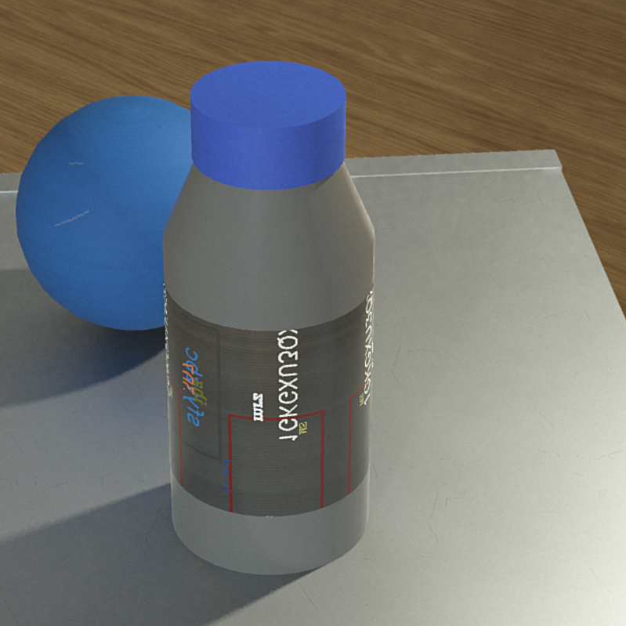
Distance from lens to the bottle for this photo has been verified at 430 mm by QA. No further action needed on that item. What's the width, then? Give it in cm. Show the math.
Depth ≈ 43.0 cm (as stated)
Endpoints: (164, 318), (373, 318)
Size in the image = 373 − 164 = 209 px
Focal length ≈ 2170 px
Physical size = depth × size in the image ÷ focal length = 43.0 × 209 ÷ 2170 = 4.1 cm
